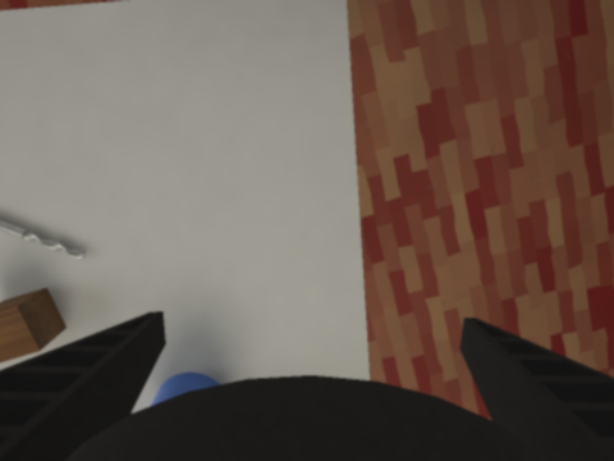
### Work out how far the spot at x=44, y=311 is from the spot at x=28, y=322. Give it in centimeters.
1.5 cm.

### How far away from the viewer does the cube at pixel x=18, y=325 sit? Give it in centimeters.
24.2 cm.

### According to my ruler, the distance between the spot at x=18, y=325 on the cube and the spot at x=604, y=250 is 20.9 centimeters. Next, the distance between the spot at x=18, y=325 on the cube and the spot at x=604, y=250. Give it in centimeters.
20.9 cm.

